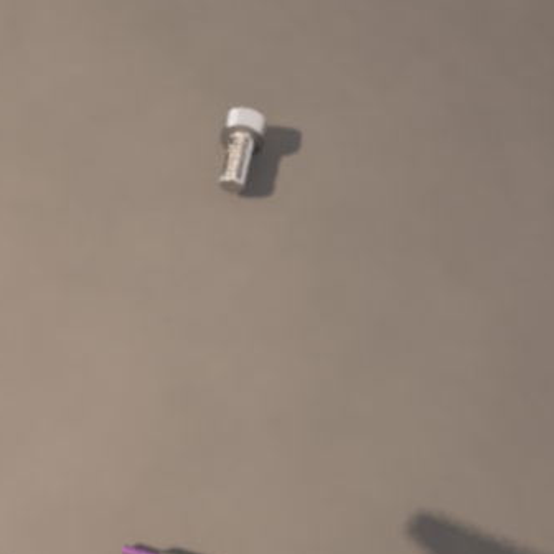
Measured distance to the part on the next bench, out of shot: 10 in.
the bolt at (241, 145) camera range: 13 in
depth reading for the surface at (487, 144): 15 in
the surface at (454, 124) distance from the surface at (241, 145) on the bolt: 5 in
